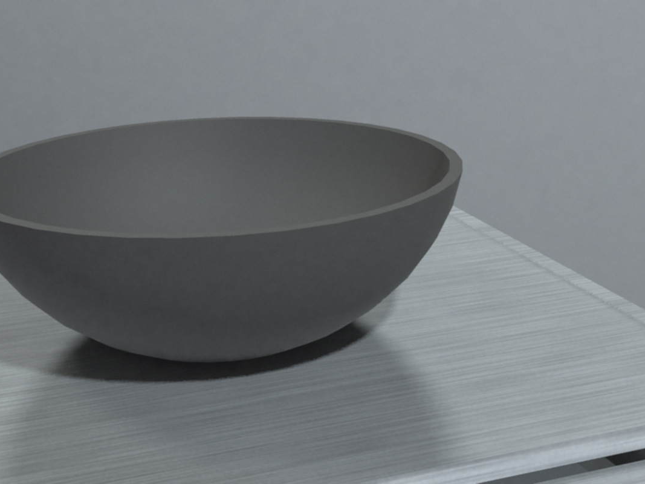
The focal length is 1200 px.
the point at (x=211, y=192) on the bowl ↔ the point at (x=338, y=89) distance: 251.8cm.
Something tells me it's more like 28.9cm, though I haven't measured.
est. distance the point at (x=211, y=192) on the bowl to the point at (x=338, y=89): 251.8cm.
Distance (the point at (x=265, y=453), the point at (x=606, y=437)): 6.7cm.
